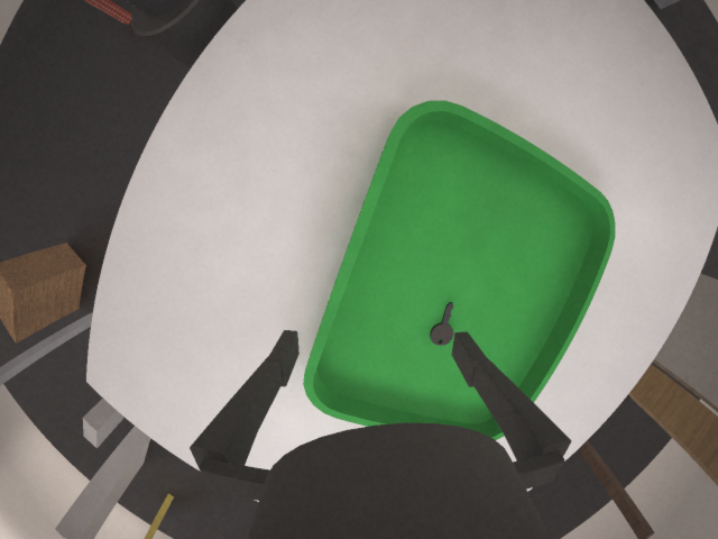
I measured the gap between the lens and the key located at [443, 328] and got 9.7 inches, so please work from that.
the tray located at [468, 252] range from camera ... 9.2 inches
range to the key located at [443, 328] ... 9.7 inches
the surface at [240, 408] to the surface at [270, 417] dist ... 8.4 inches
